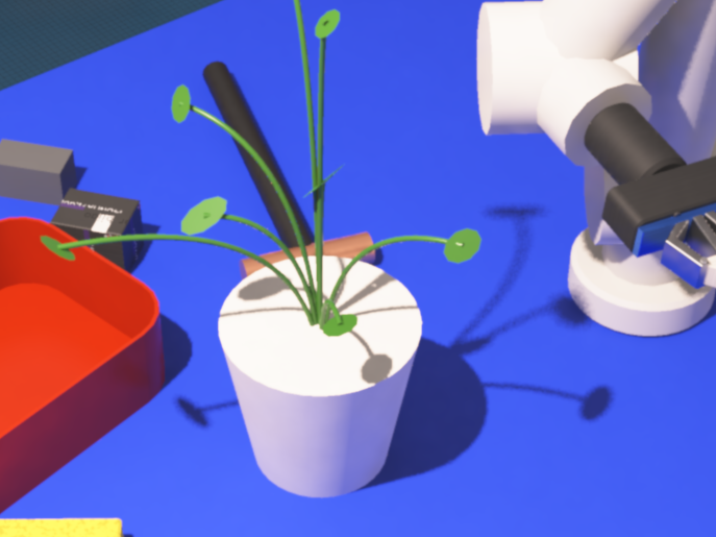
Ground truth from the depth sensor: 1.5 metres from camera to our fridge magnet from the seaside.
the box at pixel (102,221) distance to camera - 1.5 metres
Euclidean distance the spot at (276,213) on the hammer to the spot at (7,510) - 0.4 metres
